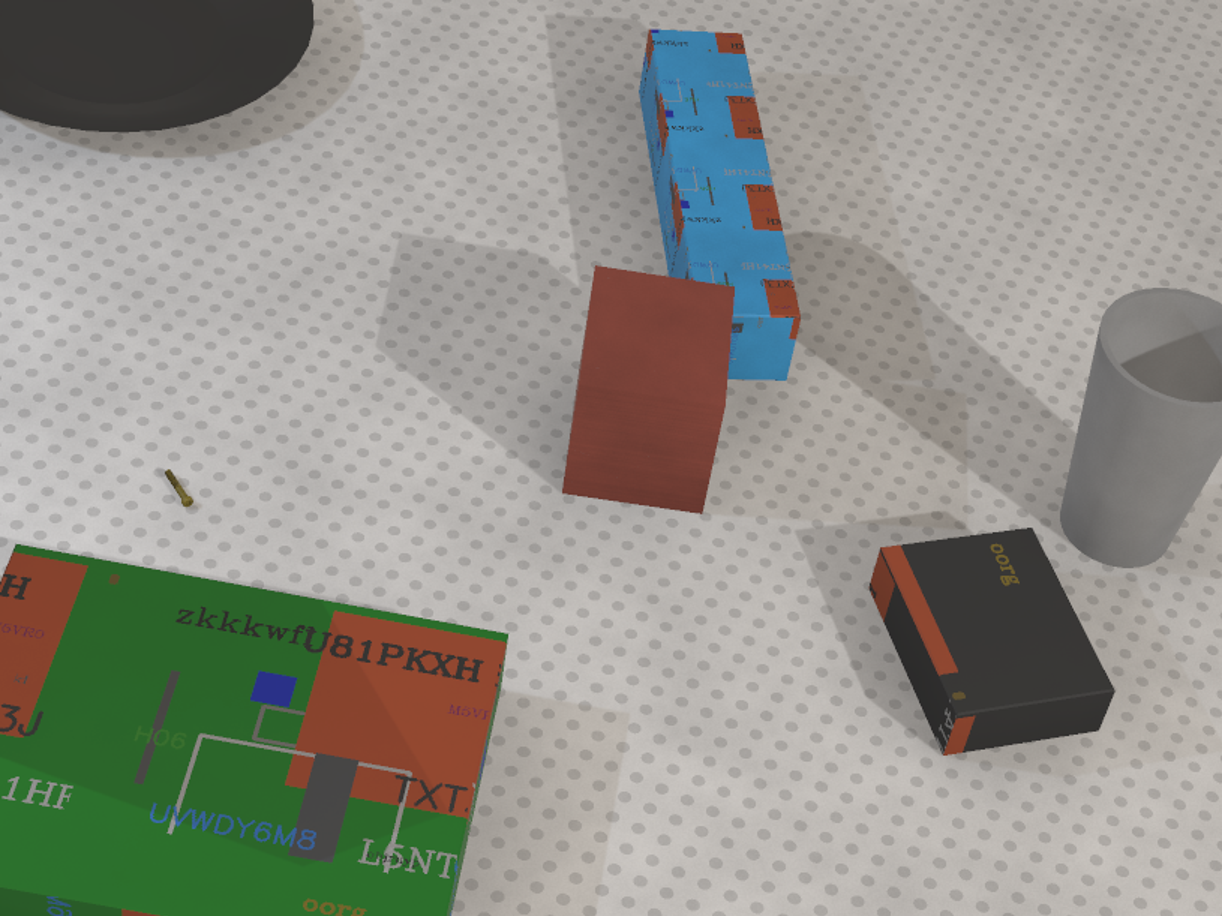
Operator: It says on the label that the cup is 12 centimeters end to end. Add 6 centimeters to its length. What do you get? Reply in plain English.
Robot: Going by the figure you gave, it's 18 centimeters.
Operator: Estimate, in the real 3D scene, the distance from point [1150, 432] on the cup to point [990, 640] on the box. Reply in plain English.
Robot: Straight line: 10.7 centimeters.
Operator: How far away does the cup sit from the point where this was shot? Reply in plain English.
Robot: The camera is 105.6 centimeters from the cup.
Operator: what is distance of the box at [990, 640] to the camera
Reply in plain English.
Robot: The depth is 104.8 centimeters.
